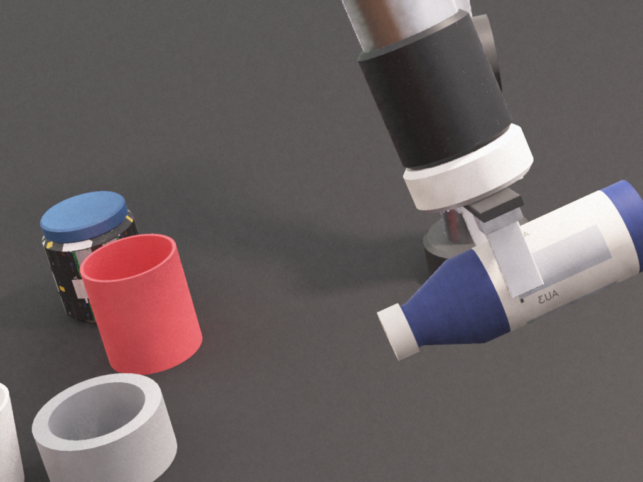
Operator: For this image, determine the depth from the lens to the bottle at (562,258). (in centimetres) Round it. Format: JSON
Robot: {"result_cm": 72}
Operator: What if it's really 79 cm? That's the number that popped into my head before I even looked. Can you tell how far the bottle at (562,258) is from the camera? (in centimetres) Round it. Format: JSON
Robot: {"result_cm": 72}
